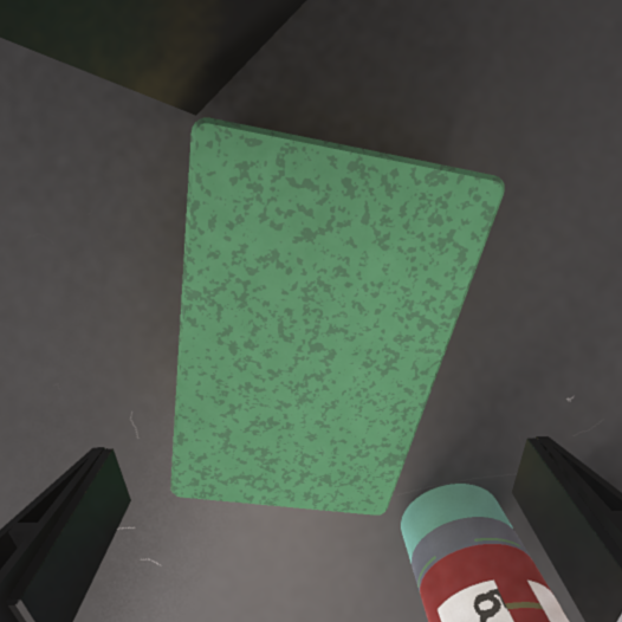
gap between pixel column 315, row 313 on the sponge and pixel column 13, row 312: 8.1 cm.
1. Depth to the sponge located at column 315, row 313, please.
6.9 cm
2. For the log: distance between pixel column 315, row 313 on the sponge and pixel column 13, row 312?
8.1 cm
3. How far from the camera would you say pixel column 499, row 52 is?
7.9 cm
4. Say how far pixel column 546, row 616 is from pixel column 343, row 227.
10.6 cm
